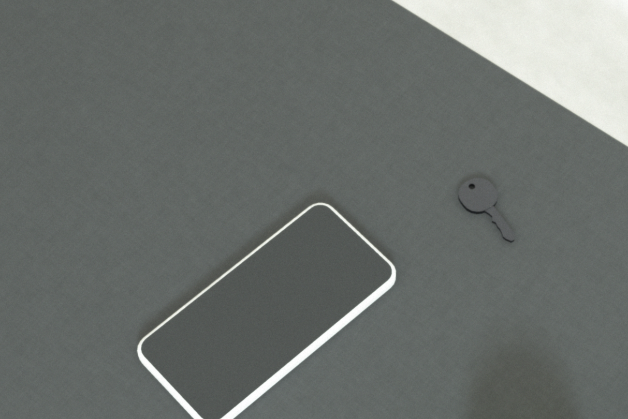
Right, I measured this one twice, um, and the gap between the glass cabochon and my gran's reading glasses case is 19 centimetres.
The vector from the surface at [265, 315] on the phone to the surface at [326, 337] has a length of 4 centimetres.
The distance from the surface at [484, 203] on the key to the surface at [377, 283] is 9 centimetres.
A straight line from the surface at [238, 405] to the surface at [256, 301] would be 7 centimetres long.
